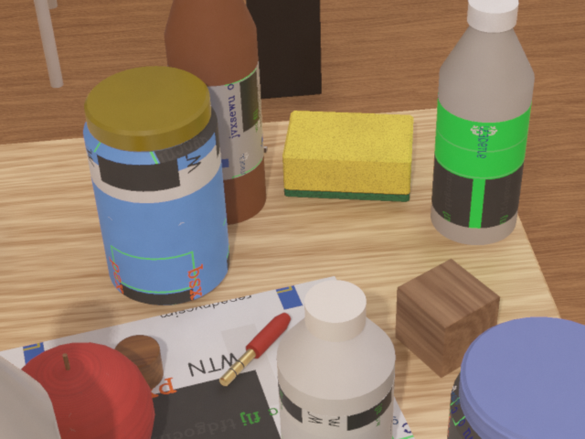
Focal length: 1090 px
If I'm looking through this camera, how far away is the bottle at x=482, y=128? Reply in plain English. It's roughly 0.686 m from the lens.
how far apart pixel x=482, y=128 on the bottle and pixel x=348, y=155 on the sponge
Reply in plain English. It comes to 0.115 m.
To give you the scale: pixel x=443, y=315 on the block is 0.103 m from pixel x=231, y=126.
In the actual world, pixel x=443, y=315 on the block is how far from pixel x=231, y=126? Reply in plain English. It's 0.103 m, as stated.
